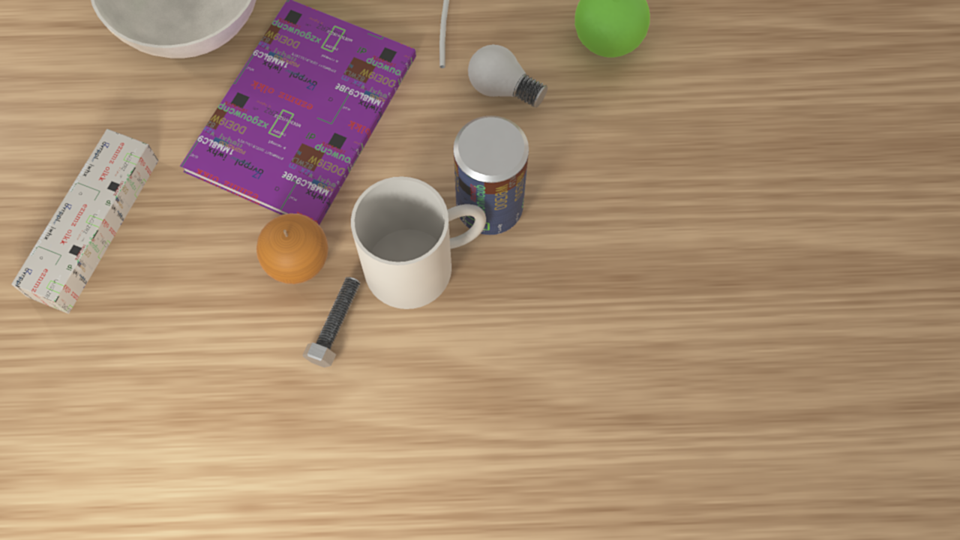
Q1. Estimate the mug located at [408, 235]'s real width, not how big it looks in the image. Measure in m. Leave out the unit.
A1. 0.104

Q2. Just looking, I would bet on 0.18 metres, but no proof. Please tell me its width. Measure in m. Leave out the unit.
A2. 0.104

